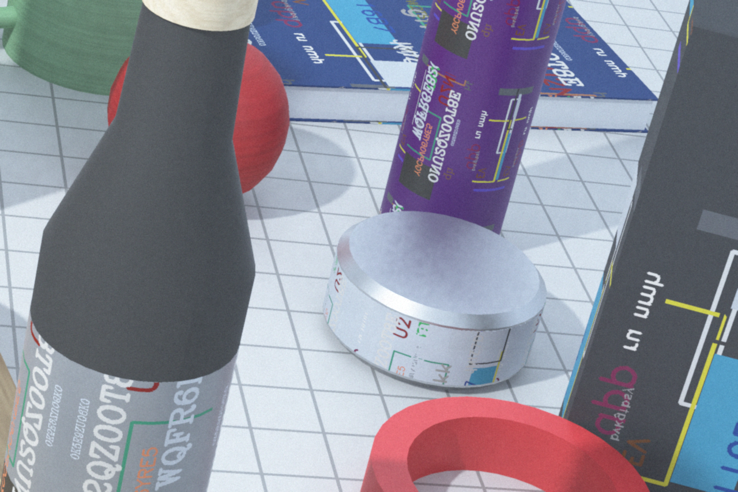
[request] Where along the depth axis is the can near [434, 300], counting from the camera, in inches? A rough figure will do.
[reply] 32 in.
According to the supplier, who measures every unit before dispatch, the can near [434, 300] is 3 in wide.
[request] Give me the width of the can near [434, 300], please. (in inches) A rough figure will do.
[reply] 3 in.
